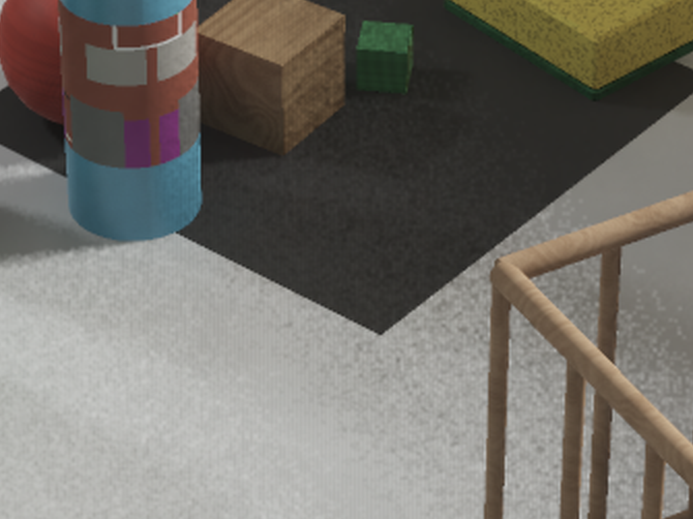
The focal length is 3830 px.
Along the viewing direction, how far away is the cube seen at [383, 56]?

About 1.78 meters.

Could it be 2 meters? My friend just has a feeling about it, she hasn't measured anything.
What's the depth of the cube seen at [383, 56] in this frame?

About 1.78 meters.

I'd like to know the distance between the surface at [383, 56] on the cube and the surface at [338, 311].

About 0.17 meters.

